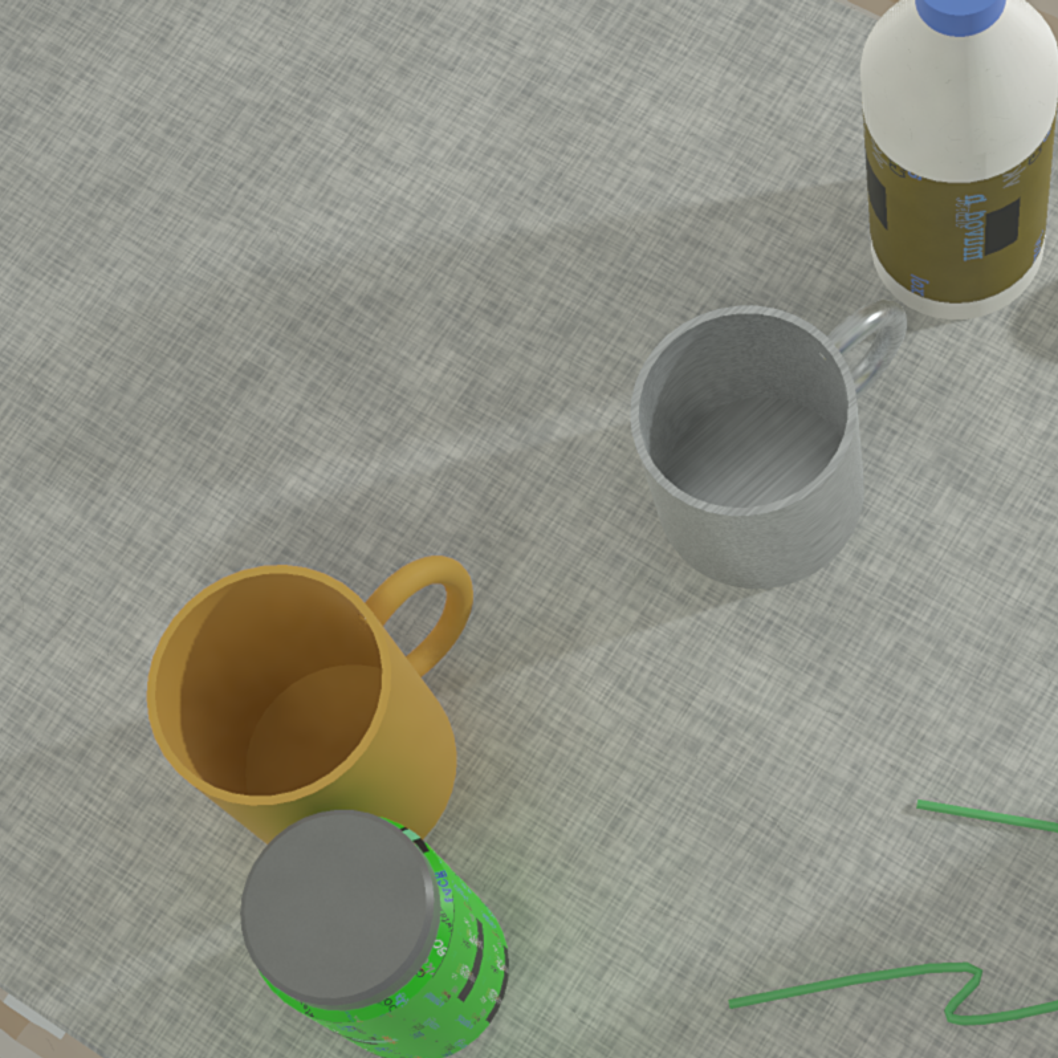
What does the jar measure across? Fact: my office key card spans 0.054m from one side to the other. 0.065m.
